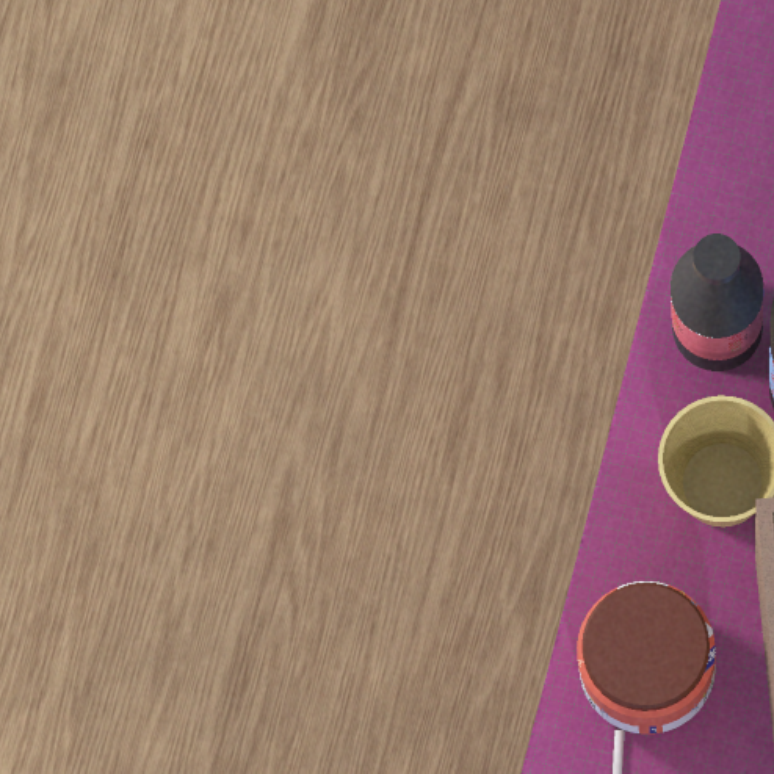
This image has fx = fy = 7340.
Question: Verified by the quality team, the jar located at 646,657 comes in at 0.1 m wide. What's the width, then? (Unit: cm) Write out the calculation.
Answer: Physical size = 10.0 cm (given)
So the width is 10.0 cm.
